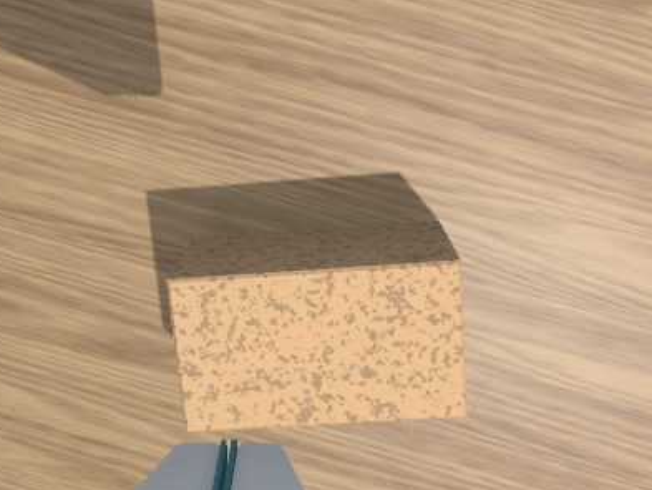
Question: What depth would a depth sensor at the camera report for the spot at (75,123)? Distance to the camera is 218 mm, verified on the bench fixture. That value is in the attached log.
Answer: 218 mm.

